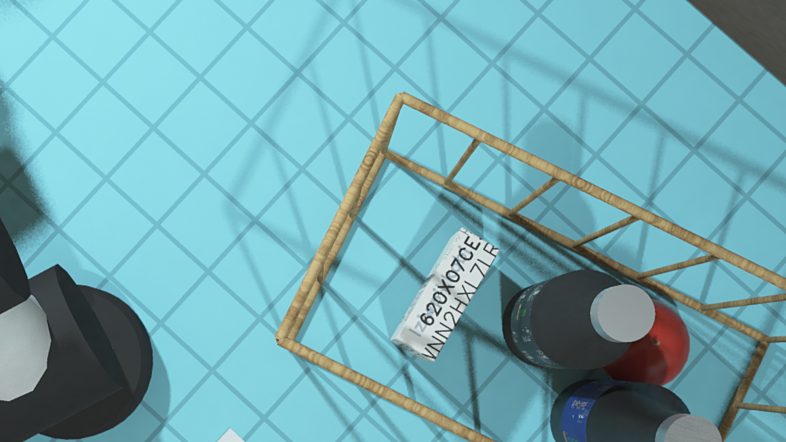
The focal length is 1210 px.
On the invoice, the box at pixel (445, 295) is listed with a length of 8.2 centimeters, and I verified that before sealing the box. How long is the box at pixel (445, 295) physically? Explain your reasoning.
Actual size ~ 8.2 cm (from the question)
Answer: 8.2 cm
